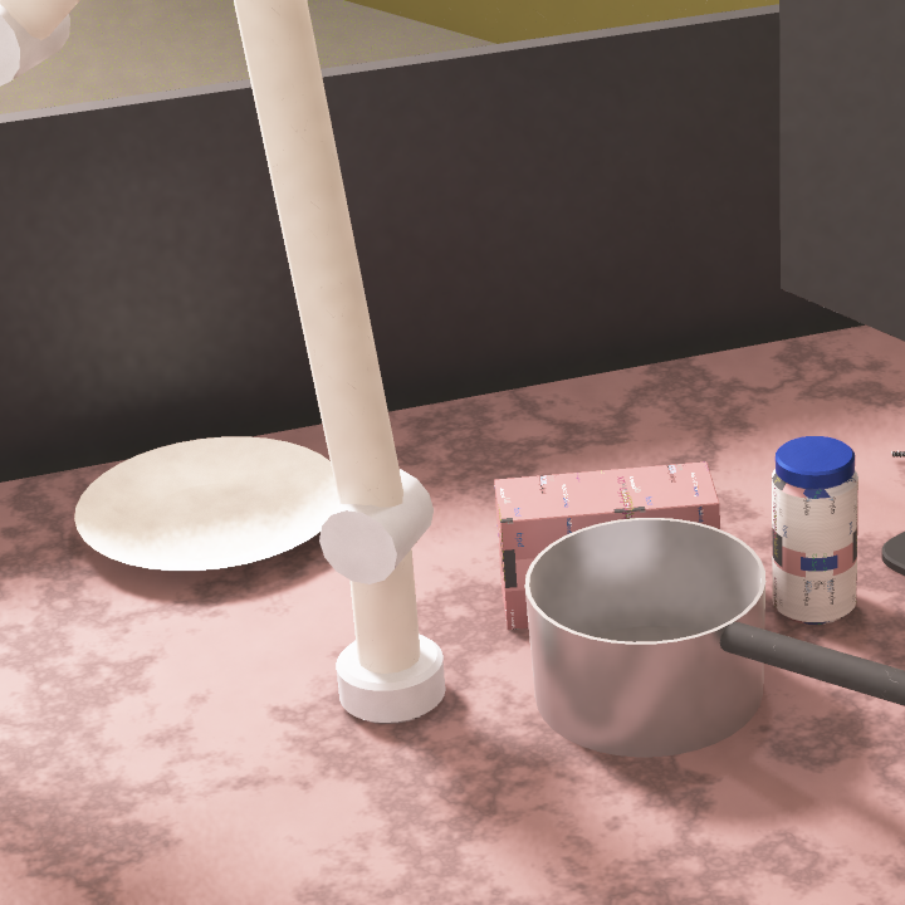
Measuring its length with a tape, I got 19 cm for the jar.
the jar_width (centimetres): 8
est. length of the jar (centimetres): 19
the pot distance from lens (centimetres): 254
